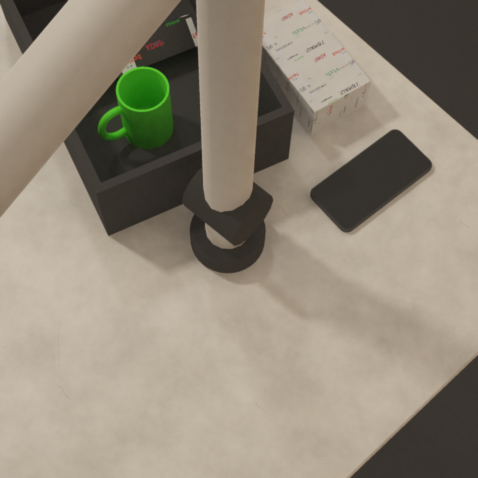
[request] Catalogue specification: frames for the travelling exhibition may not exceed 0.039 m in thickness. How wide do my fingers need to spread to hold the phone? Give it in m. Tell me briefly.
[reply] 0.08 m, roughly.
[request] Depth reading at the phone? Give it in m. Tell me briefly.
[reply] 1.2 m or so.
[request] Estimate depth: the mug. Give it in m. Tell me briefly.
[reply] 1.22 m.
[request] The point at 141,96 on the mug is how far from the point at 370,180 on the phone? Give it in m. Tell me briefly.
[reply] About 0.32 m, straight-line.
